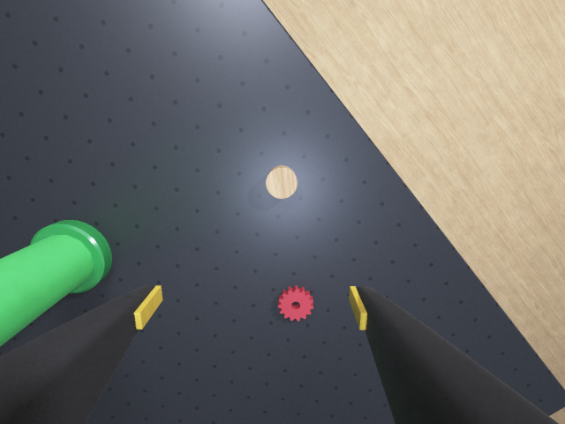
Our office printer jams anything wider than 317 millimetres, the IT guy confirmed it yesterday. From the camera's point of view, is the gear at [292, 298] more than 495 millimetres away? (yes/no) No.
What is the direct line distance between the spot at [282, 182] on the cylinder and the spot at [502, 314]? 343 millimetres.
